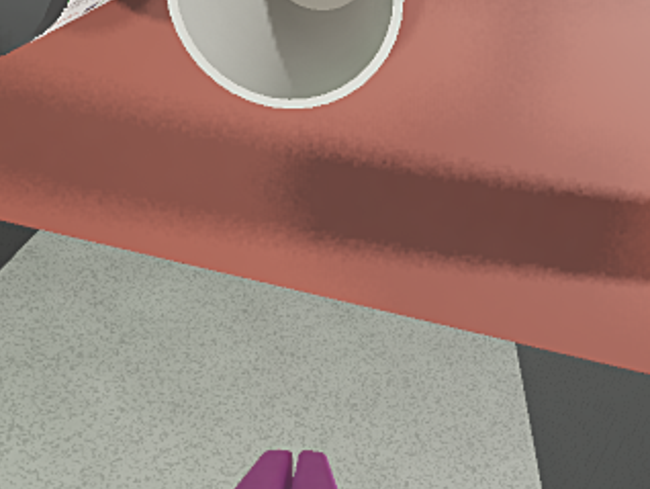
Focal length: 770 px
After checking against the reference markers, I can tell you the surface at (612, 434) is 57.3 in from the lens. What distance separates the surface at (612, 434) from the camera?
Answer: 57.3 in
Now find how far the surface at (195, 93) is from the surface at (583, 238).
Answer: 7.6 in
